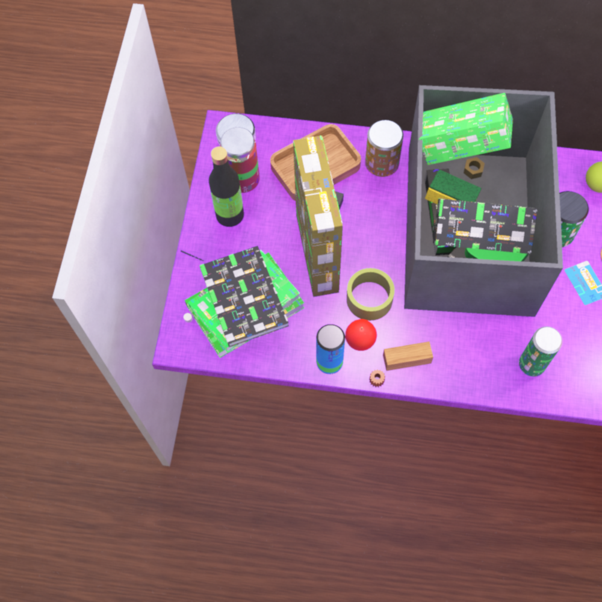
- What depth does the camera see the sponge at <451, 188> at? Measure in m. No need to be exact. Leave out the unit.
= 1.8
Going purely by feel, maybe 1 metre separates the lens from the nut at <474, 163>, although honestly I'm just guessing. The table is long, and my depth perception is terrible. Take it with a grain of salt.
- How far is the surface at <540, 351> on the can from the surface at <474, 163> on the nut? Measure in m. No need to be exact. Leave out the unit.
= 0.5
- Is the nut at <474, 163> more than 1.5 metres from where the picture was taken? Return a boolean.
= true
